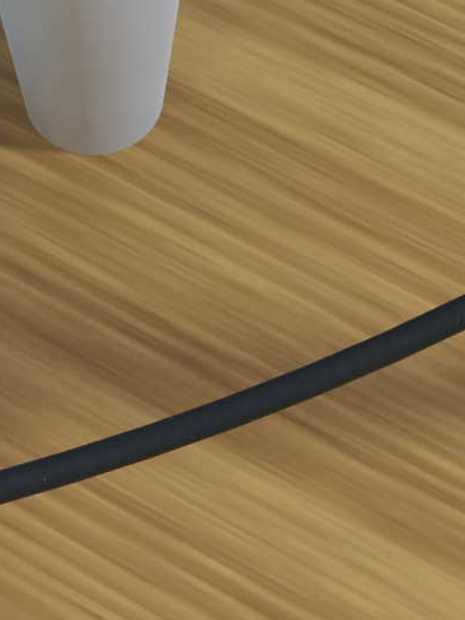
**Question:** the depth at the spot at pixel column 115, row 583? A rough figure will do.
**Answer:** 67 centimetres, roughly.

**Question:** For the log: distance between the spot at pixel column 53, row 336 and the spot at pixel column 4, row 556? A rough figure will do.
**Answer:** They're about 7 centimetres apart.

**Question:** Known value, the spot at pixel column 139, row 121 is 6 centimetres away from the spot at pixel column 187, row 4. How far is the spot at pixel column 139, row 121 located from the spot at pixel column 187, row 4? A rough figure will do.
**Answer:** You said it's 6 centimetres.

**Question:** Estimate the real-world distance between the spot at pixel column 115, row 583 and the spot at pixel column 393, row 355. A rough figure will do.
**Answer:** Straight line: 17 centimetres.

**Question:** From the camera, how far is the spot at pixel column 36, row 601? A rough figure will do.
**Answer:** That's 65 centimetres.

